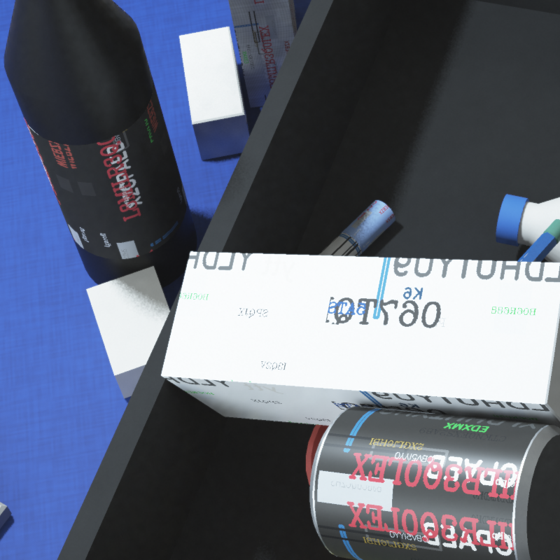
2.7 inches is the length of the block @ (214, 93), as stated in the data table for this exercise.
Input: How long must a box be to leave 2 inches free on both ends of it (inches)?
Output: 6.7 inches
